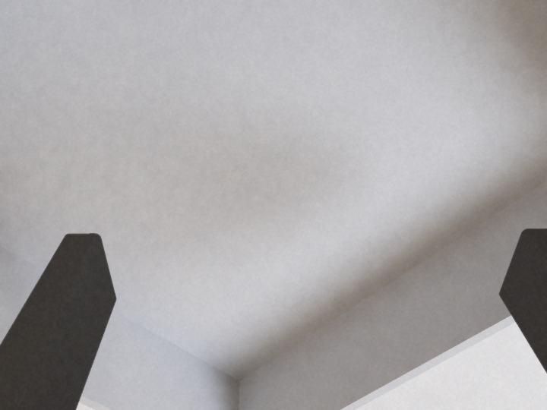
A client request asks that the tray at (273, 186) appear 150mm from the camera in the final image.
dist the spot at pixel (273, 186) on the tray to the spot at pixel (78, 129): 59mm
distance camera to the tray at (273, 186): 144mm
